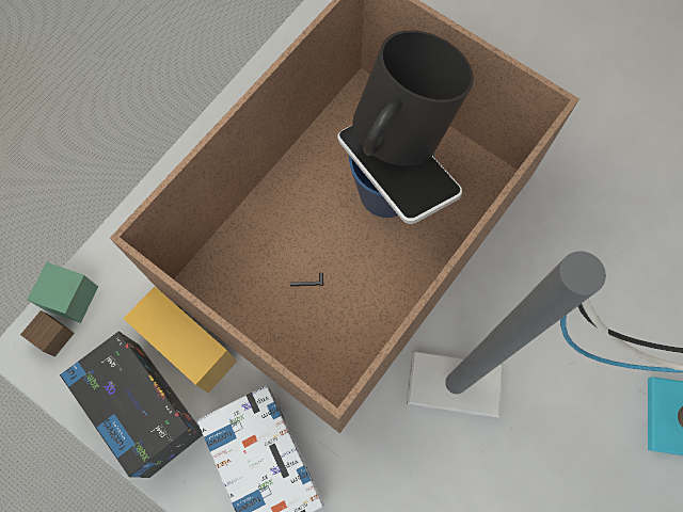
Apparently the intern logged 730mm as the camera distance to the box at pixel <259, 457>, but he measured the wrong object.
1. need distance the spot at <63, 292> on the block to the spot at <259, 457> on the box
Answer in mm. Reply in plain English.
276mm or so.
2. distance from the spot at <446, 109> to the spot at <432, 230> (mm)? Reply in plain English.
I get 205mm.
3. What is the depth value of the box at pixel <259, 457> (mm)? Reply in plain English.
Looks like 640mm.
